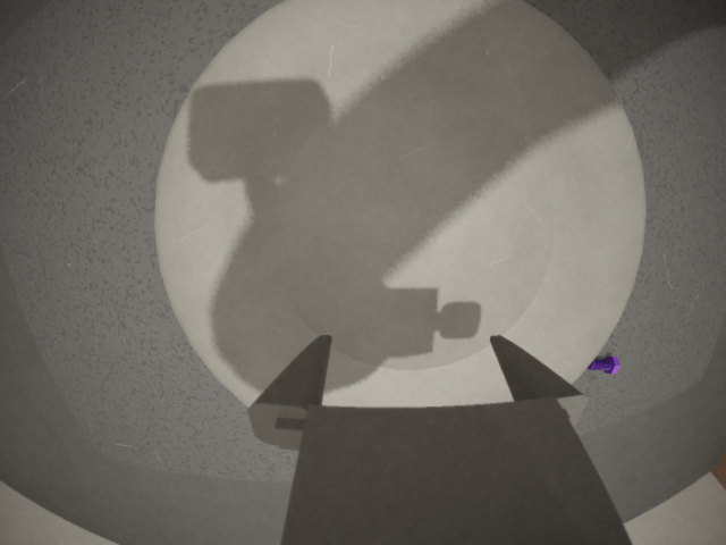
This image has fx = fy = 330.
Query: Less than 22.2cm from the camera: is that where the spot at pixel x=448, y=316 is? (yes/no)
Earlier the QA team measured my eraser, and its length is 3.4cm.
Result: yes
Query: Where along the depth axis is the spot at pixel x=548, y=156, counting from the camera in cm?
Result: roughly 14.7cm
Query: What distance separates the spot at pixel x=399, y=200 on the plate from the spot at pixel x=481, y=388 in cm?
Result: roughly 12.3cm
